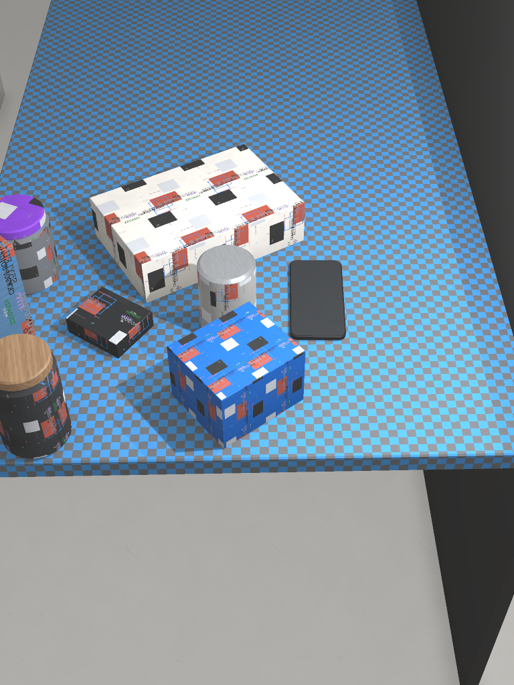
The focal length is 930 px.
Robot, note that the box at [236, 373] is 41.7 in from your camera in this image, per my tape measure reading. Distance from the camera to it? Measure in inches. 41.7 in
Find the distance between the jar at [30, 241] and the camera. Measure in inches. 47.9 in
